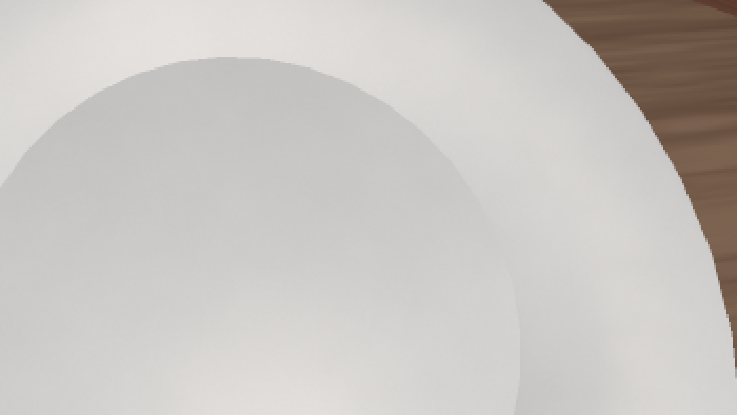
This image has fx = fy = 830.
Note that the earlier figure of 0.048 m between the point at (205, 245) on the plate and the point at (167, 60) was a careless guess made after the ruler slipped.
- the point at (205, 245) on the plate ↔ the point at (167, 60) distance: 0.057 m
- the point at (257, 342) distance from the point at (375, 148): 0.069 m
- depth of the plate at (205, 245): 0.226 m
